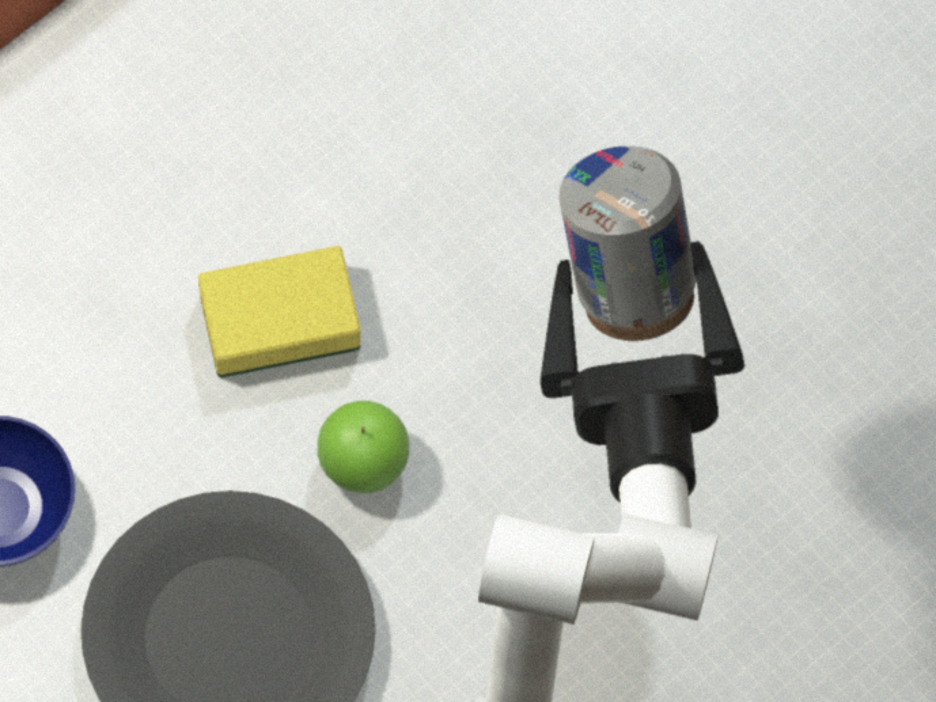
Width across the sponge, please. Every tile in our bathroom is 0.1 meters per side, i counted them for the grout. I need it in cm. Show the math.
Distance ≈ 377.8 cm
Edge pixels: (207, 326), (352, 296)
Apparent span = √((352 - 207)² + (326 - 296)²) = 148 px
Focal length ≈ 5180 px
Actual span = distance · apparent span / focal length = 377.8 · 148 / 5180 = 10.8 cm
